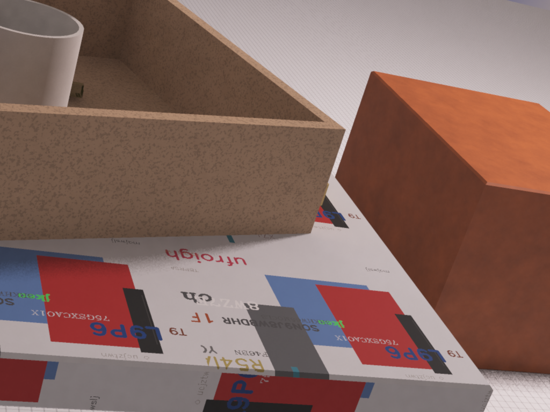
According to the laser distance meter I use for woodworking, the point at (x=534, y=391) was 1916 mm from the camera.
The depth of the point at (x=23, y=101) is 619 mm.
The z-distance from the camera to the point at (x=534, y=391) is 1916 mm.
